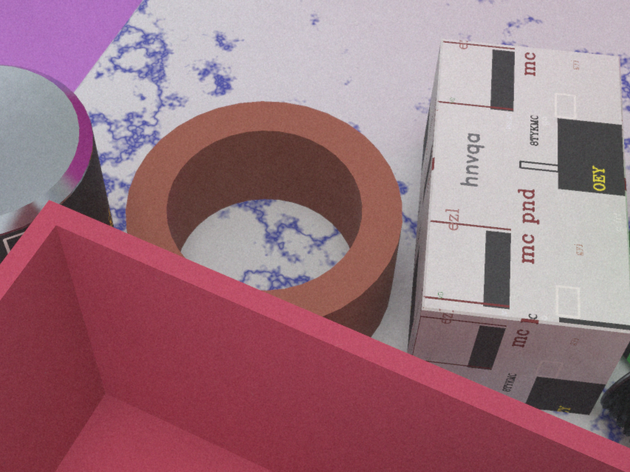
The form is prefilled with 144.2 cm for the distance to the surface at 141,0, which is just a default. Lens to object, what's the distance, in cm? 170.1 cm
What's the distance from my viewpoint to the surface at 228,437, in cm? 41.4 cm
